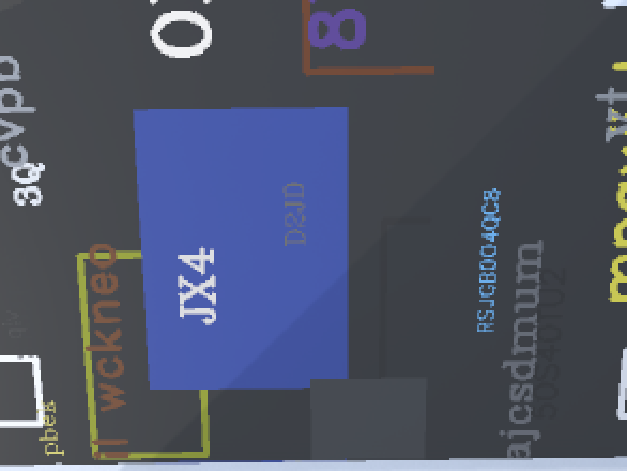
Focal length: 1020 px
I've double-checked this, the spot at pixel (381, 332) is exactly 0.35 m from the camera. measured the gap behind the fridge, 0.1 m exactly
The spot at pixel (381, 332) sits 0.35 m from the camera.
